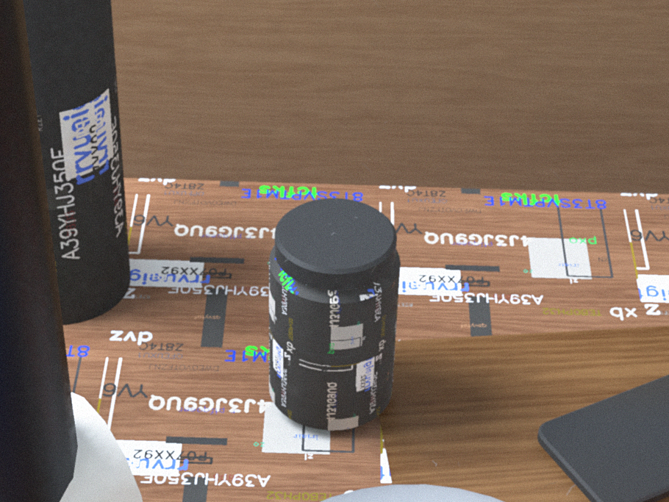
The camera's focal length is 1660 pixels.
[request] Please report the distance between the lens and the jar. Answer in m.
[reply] I'd estimate 0.894 meters.
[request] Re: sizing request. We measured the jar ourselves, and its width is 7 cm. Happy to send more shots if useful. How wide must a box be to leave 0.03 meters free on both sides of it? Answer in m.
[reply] That comes to 0.13 meters.
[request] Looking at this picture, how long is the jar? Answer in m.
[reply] 0.131 meters.
